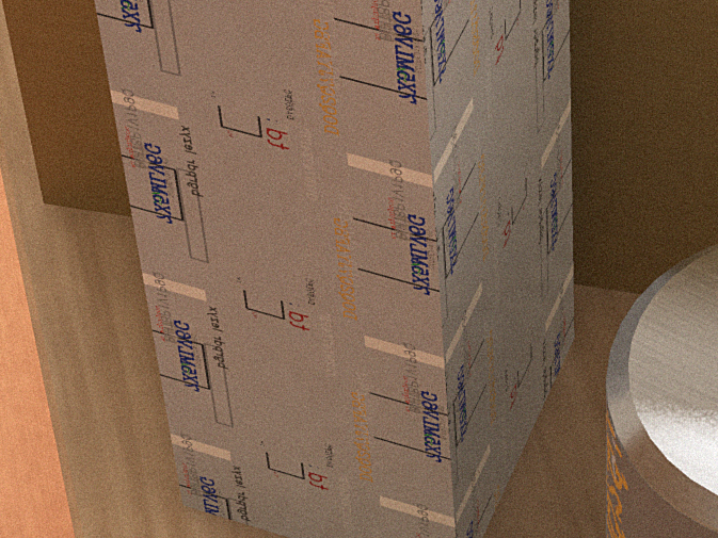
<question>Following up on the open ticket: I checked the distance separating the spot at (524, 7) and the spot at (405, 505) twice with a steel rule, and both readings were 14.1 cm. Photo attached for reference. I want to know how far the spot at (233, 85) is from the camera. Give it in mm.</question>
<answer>721 mm</answer>
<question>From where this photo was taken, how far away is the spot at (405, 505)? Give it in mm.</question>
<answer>822 mm</answer>
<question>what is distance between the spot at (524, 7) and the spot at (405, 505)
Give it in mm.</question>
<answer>141 mm</answer>
